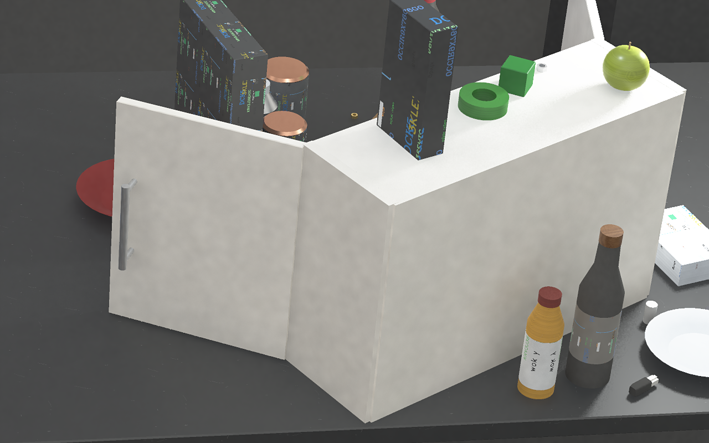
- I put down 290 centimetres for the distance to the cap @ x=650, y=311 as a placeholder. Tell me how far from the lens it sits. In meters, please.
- 3.38 metres
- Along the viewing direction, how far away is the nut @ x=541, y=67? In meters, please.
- 3.28 metres
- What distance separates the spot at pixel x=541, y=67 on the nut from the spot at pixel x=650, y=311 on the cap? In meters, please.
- 0.38 metres
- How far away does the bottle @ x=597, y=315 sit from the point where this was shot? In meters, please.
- 3.2 metres
